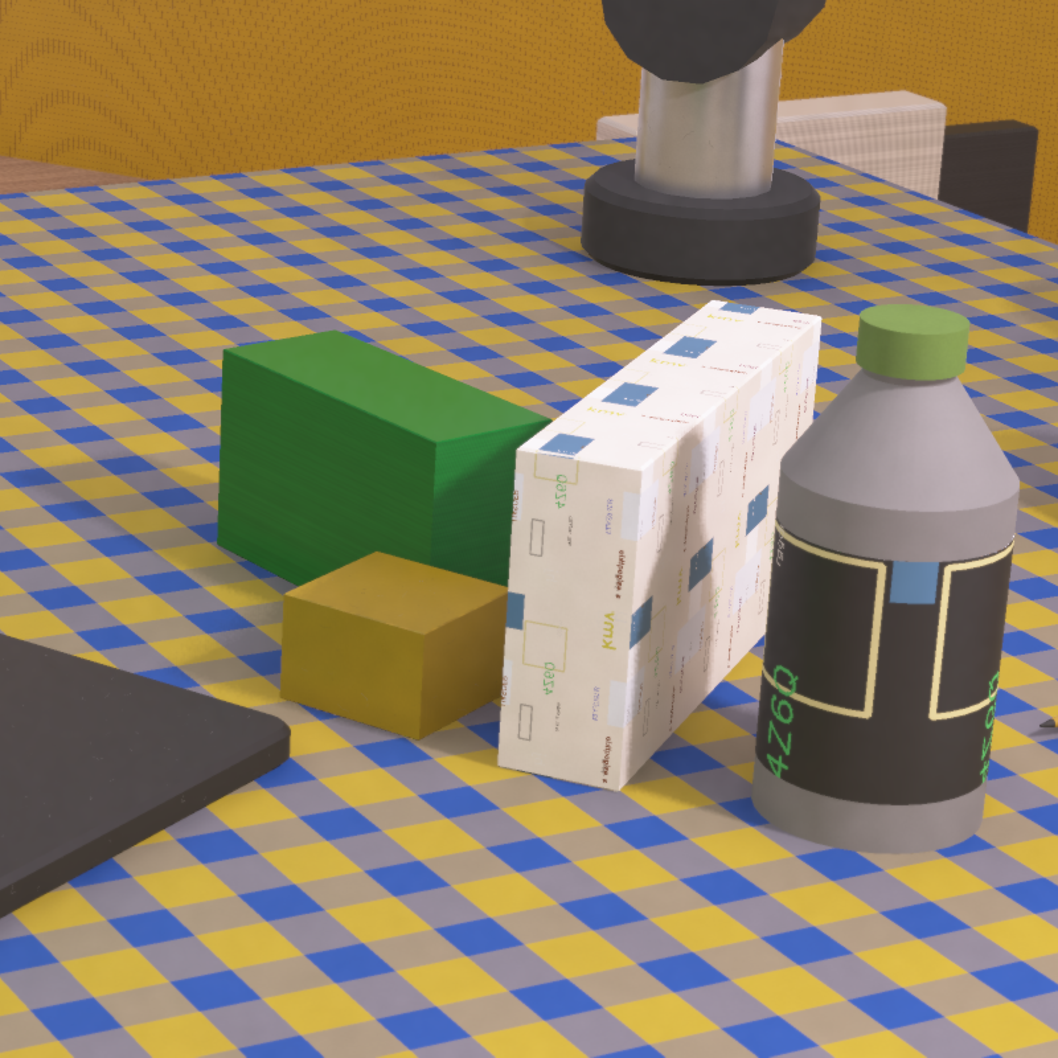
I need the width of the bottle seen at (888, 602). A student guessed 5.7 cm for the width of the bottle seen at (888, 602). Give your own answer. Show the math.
Depth ~ 96.5 cm
Edges: (772, 567), (1008, 589)
Apparent size = sqrt((1008 - 772)**2 + (589 - 567)**2) = 237 px
Focal length ~ 3460 px
Physical size = depth * apparent size / focal length = 96.5 * 237 / 3460 = 6.6 cm
